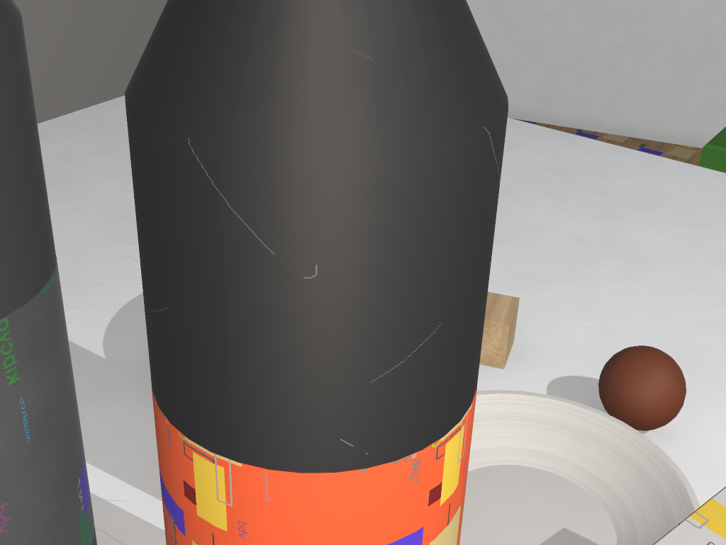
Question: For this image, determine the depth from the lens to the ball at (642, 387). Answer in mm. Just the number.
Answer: 461

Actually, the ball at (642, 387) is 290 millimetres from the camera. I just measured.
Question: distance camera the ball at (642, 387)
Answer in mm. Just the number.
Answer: 290

